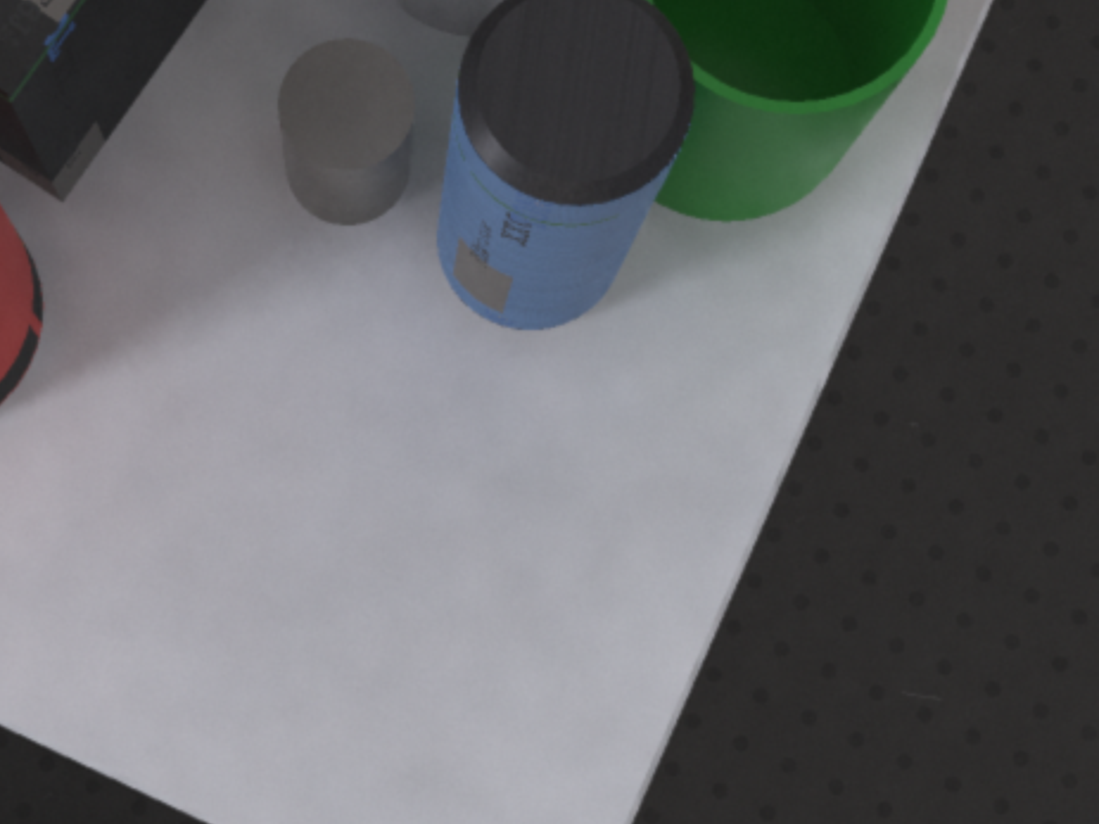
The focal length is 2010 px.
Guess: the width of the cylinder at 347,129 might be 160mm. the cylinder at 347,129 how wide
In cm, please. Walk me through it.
Distance from the camera ≈ 52.8 cm
Edges: (281, 131), (411, 131)
Span in pixels = 411 − 281 = 130 px
Actual span = distance from the camera × span in pixels ÷ focal length = 52.8 × 130 ÷ 2010 = 3.4 cm
